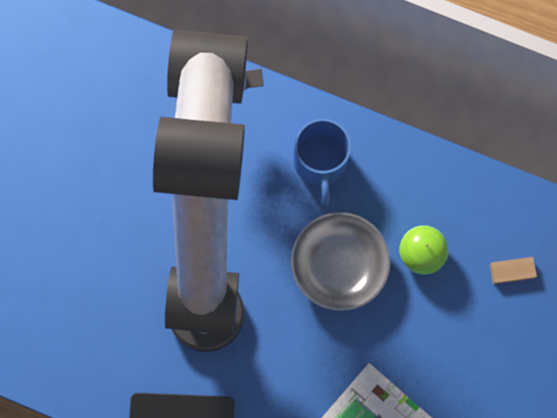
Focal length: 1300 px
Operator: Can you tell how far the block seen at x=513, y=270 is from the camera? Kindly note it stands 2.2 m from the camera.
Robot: 2.2 m
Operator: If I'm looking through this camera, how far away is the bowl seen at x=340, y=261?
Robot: 2.2 m
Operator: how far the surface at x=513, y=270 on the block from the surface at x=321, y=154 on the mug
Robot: 0.4 m
